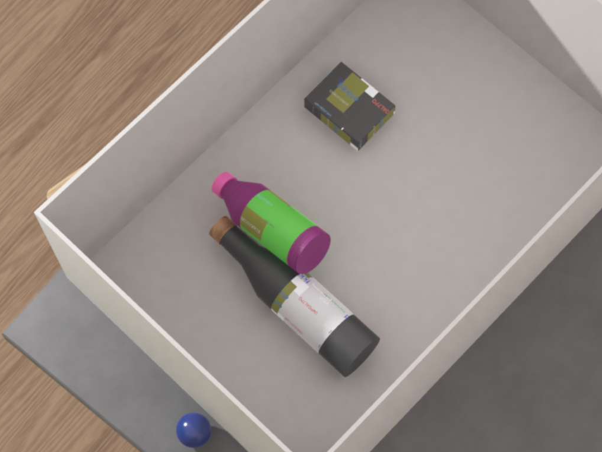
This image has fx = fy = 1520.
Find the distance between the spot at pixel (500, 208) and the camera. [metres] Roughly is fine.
Roughly 1.8m.
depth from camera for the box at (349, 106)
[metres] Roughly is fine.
Roughly 1.8m.
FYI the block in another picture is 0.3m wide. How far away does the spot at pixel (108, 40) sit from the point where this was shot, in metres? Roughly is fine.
Roughly 2.7m.
